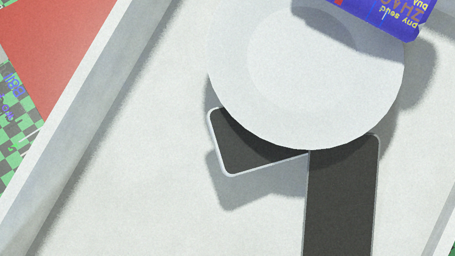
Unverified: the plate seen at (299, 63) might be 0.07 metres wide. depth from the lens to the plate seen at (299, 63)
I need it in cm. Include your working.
Actual size ≈ 20.9 cm
Edges: (219, 3), (375, 125)
Size in pixels = √((375 − 219)² + (125 − 3)²) = 198 px
Focal length ≈ 1310 px
Depth = focal length × actual size / size in pixels = 1310 × 20.9 / 198 = 138.3 cm
